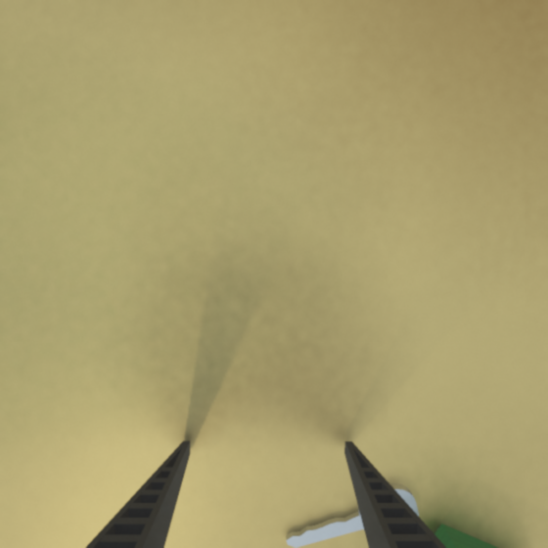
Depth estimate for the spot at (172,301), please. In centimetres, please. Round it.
roughly 12 centimetres
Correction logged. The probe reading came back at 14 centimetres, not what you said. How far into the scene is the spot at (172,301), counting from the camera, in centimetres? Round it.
14 centimetres
